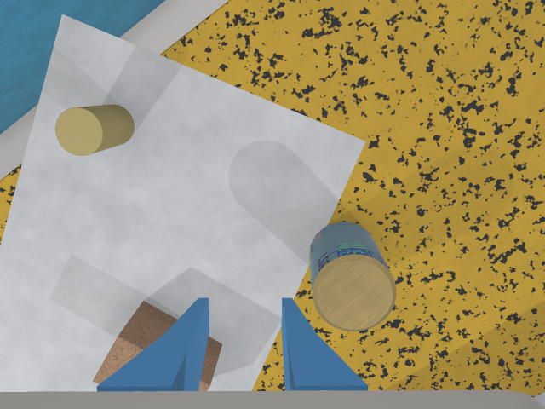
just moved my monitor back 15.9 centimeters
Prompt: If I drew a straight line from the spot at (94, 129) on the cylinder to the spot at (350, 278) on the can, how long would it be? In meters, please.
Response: 0.261 m

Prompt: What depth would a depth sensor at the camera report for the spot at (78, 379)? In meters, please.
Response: 0.57 m

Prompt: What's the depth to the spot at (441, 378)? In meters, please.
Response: 0.544 m

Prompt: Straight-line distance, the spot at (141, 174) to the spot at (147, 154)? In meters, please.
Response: 0.023 m

